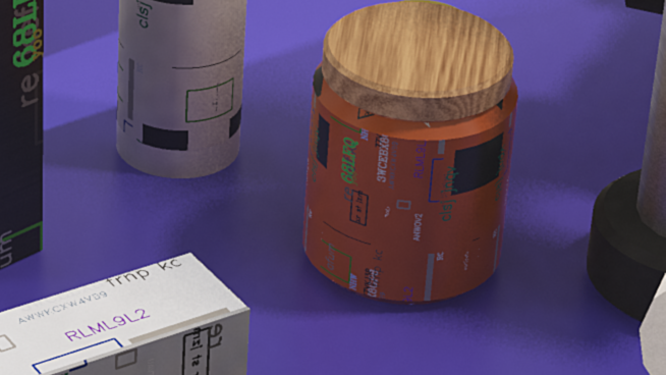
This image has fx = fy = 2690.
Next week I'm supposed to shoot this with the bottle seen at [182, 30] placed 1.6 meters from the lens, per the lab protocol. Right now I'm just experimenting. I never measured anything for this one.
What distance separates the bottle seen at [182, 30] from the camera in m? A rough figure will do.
1.18
